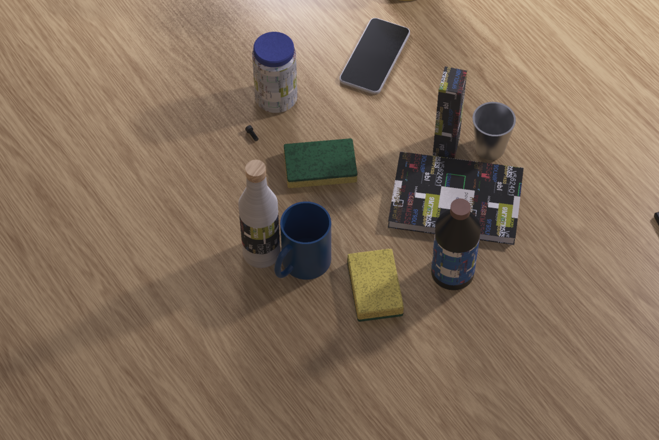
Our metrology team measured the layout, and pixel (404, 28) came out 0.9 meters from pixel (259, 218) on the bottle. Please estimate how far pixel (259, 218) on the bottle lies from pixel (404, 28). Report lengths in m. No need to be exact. 0.9 meters
